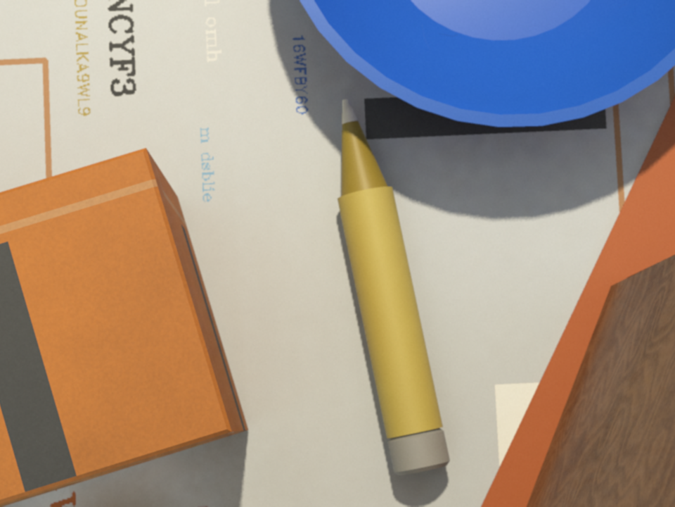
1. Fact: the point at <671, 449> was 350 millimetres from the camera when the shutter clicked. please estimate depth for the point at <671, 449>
350 millimetres
